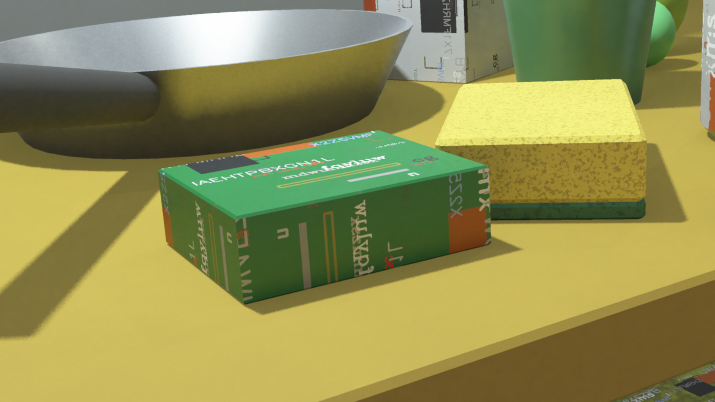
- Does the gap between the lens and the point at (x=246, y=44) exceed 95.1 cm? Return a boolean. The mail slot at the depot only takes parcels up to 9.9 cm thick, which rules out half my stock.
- False.
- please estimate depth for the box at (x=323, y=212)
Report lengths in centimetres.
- 31.3 cm.
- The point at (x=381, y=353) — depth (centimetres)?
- 27 cm.
